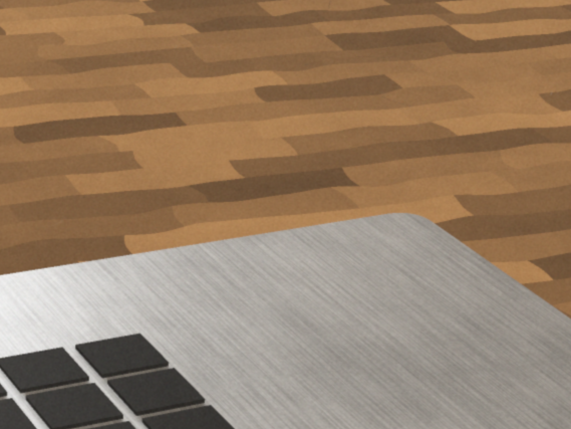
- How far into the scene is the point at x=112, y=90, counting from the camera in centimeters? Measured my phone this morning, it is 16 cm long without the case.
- 67.2 centimeters
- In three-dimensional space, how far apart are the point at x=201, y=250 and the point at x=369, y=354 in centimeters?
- 6.8 centimeters
